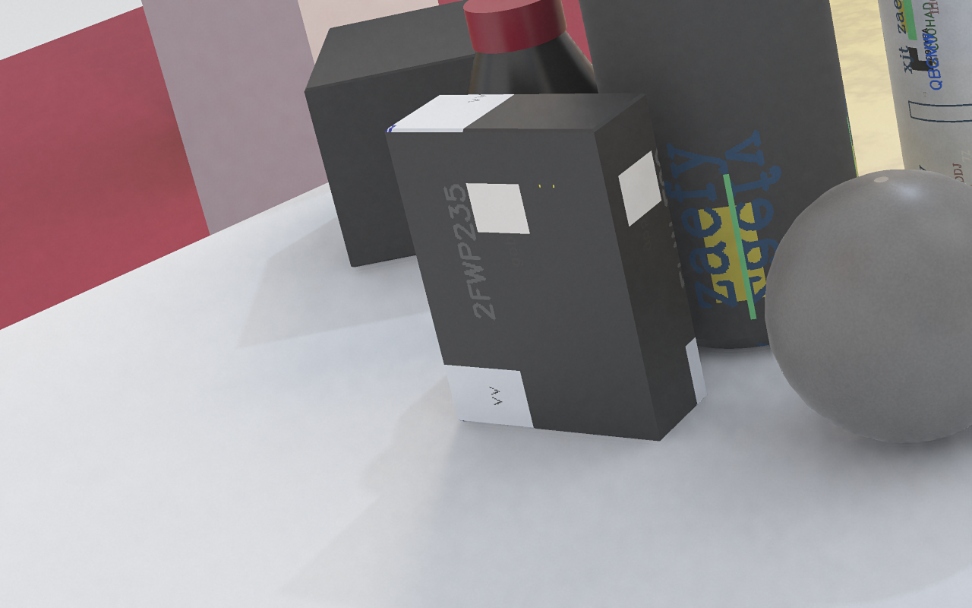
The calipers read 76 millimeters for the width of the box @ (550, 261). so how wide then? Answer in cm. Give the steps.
True size ≈ 7.6 cm (your figure)
So the width is 7.6 cm.
